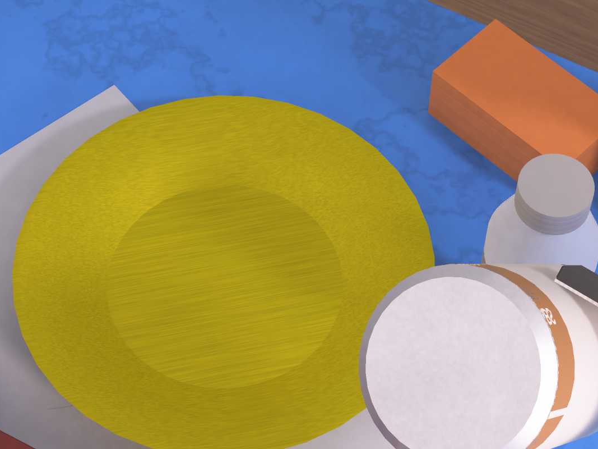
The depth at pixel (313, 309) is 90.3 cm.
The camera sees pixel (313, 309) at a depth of 90.3 cm.
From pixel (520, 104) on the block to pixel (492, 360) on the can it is 33.6 cm.
